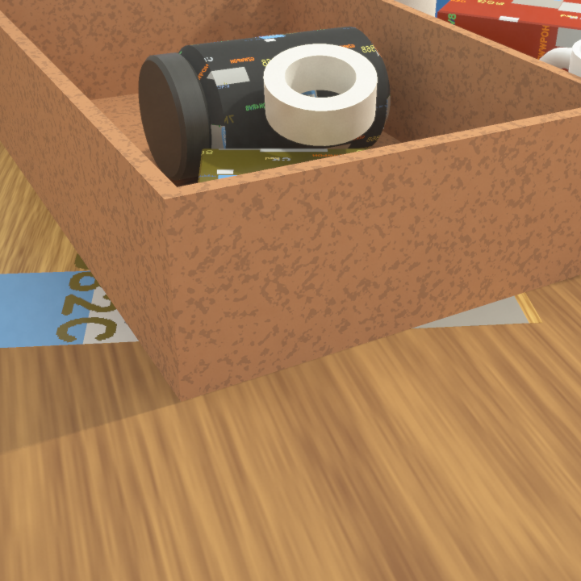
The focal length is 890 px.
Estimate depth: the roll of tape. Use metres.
I'd estimate 0.379 metres.

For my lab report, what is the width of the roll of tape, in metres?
I'd put it at 0.048 metres.

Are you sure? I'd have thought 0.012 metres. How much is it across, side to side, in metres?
Maybe 0.048 metres.

